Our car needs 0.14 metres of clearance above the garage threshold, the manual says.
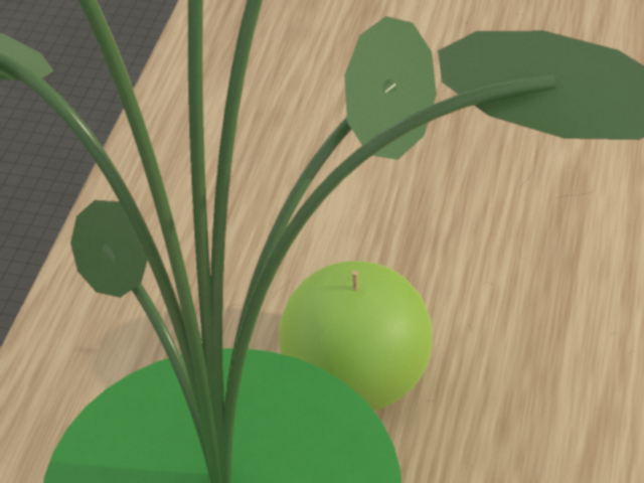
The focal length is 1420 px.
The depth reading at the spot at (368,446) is 0.49 metres.
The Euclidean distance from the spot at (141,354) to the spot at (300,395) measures 0.18 metres.
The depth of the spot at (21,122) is 2 metres.
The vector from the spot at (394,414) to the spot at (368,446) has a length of 0.15 metres.
